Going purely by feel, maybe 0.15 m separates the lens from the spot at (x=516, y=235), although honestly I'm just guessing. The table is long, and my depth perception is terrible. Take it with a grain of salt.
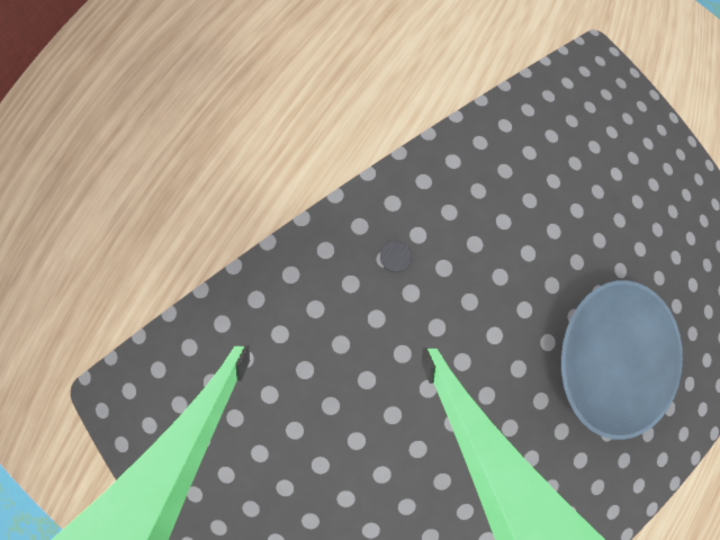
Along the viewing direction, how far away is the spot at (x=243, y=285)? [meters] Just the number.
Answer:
0.302
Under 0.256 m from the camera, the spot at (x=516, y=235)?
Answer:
no
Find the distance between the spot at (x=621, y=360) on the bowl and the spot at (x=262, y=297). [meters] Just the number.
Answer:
0.274
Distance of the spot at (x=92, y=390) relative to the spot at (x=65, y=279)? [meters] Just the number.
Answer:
0.095
